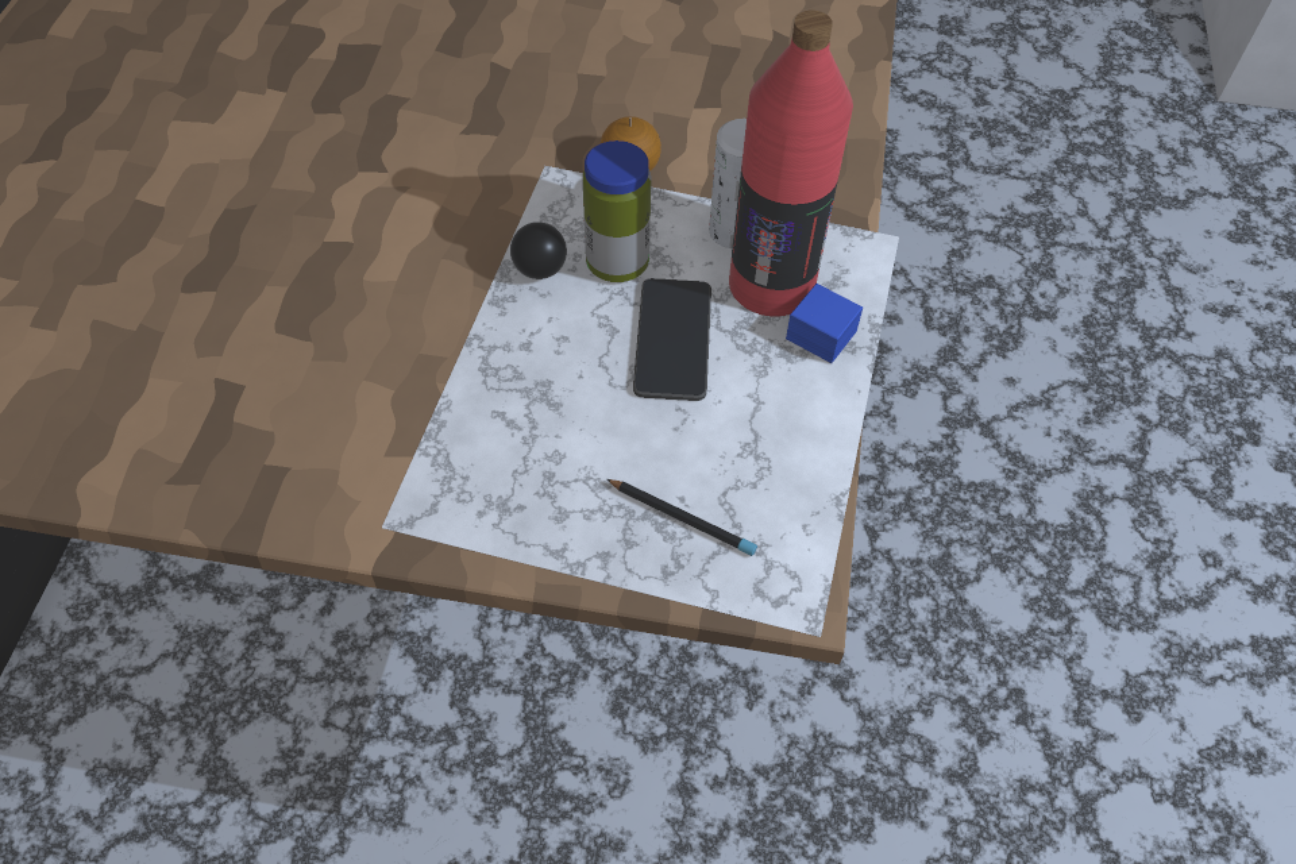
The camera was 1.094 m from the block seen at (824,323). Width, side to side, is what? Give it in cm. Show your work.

Distance from the camera ≈ 109.4 cm (as stated)
Opposite edges: (797, 308), (851, 337)
Size in pixels = √((851 - 797)² + (337 - 308)²) = 61 px
Focal length ≈ 1150 px
Real size = distance from the camera · size in pixels / focal length = 109.4 · 61 / 1150 = 5.8 cm
